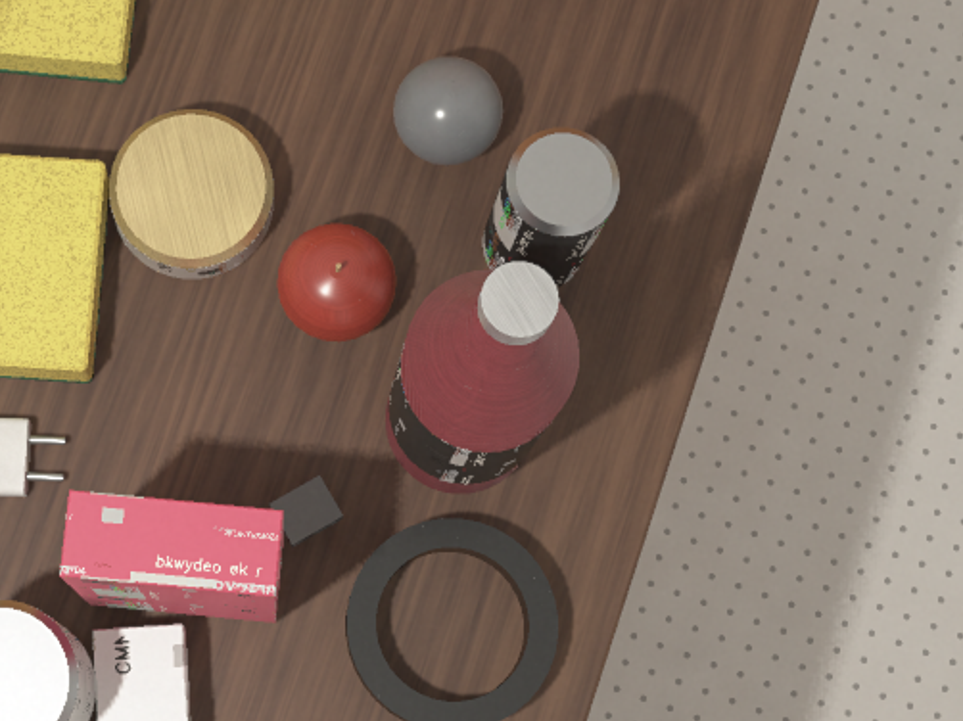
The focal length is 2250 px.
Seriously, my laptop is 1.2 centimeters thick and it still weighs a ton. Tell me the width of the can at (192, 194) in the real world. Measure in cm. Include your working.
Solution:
Distance from the camera: about 115.7 cm
Edges: (110, 194), (273, 194)
Span in pixels = 273 - 110 = 163 px
True span = distance from the camera * span in pixels / focal length = 115.7 * 163 / 2250 = 8.4 cm
